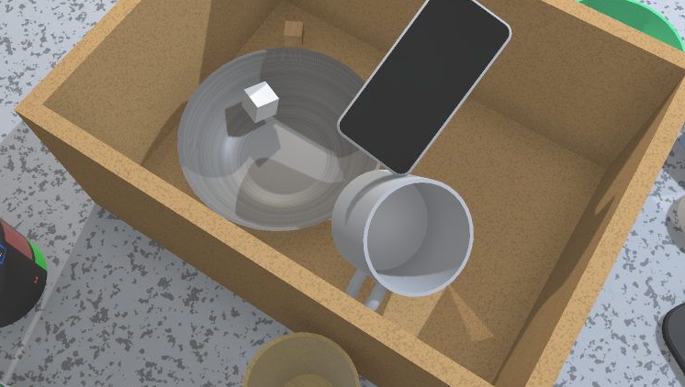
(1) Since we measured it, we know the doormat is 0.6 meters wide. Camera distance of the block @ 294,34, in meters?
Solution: 0.682
